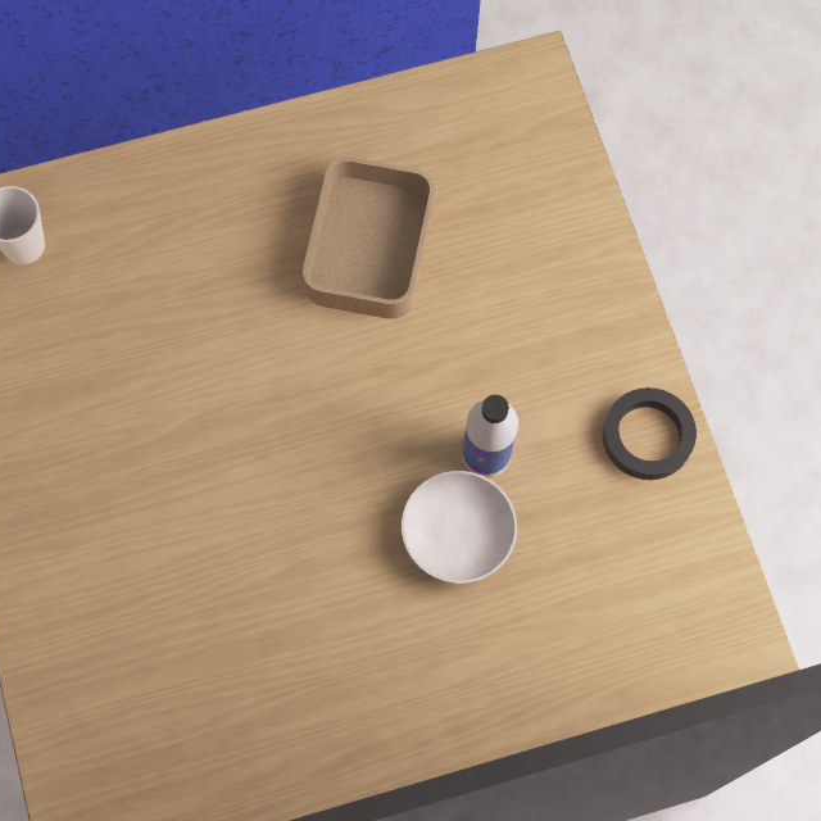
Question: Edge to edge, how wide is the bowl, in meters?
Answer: 0.13 meters

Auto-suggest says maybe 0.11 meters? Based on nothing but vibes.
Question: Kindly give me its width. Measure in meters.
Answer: 0.13 meters

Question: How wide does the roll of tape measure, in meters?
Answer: 0.11 meters

